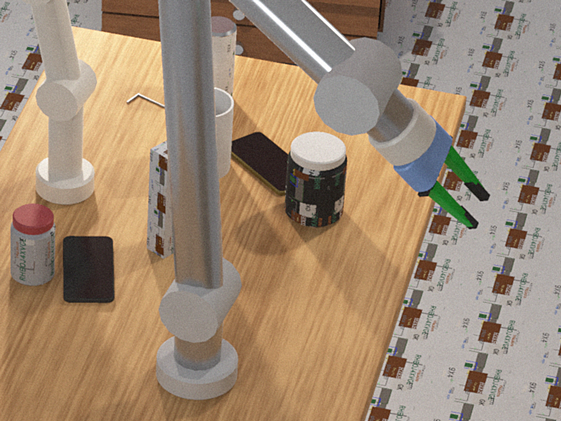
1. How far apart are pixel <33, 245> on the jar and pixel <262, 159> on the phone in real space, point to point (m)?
My estimate is 0.5 m.
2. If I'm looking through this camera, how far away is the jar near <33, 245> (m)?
The depth is 4.2 m.
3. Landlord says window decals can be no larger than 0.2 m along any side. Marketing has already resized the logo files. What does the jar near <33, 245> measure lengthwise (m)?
I'd put the jar near <33, 245> at 0.1 m.
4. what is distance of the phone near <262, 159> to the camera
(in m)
I'd say 4.5 m.
